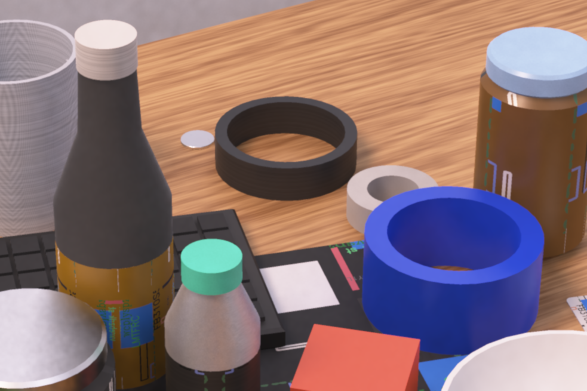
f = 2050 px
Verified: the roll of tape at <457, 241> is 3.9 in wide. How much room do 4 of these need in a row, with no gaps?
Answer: 15.6 in
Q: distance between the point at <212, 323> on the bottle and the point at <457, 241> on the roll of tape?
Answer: 10.2 in
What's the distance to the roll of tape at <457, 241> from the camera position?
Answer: 47.7 in
